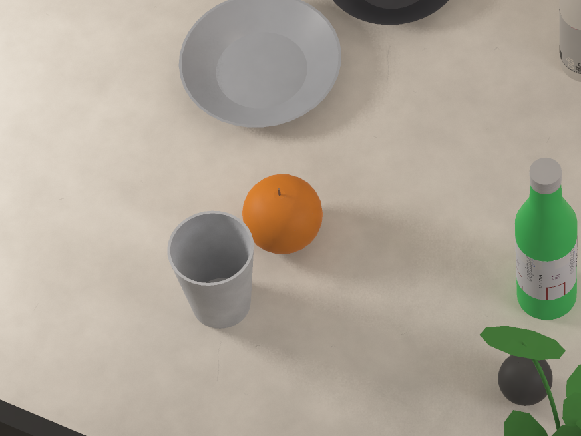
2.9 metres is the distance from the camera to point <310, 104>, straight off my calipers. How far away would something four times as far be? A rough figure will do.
11.6 metres.
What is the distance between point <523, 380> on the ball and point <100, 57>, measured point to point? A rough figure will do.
About 0.6 metres.
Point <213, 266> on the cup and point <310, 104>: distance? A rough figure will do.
About 0.2 metres.
